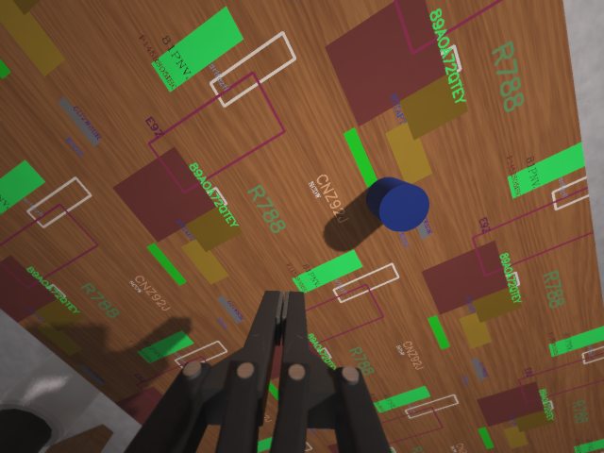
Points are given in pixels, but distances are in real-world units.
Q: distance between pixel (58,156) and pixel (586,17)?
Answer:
Around 139.4 centimetres.
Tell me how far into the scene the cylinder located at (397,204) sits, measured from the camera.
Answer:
Around 15.8 centimetres.
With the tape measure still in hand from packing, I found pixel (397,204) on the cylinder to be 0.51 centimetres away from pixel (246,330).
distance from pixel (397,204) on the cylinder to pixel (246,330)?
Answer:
I think there's been a mix-up: it looks like 20.2 centimetres, not 0.51 centimetres.
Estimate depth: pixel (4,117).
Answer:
Around 17.7 centimetres.
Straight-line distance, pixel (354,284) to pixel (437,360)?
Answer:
Around 14.4 centimetres.
